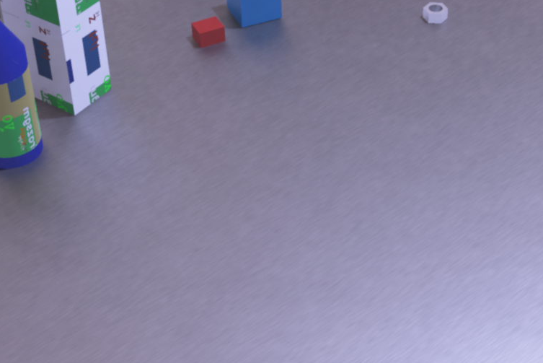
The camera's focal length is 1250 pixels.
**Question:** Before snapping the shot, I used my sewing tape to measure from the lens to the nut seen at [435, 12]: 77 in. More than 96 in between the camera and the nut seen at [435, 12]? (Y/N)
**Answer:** N

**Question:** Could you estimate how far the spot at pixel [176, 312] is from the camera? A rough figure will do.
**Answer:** roughly 59 in

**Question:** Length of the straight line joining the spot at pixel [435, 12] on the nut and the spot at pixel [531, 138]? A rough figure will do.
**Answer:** roughly 13 in

